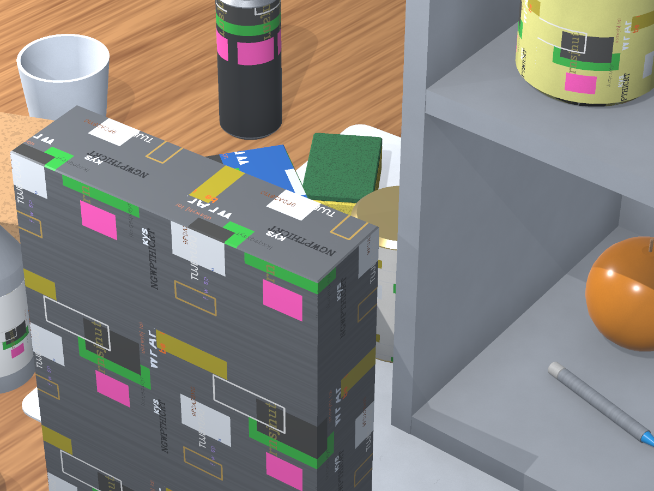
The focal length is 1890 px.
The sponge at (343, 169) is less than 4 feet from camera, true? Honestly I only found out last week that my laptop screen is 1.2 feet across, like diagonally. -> No
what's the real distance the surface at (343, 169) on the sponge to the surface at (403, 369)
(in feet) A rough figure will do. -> Looks like 1 foot.
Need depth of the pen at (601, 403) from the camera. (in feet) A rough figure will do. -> Maybe 4 feet.
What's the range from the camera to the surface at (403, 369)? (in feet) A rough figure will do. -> Maybe 4 feet.
